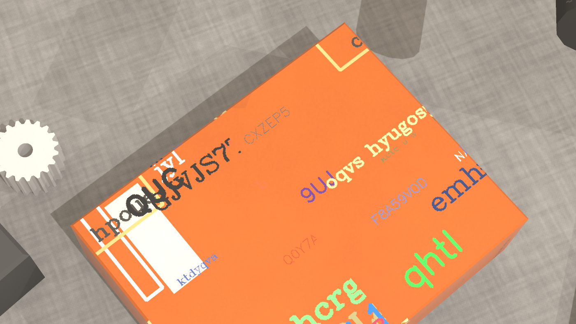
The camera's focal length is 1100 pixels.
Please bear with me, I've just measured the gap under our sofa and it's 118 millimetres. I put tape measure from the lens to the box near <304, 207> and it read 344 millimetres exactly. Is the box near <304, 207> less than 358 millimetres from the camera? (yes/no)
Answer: Yes.
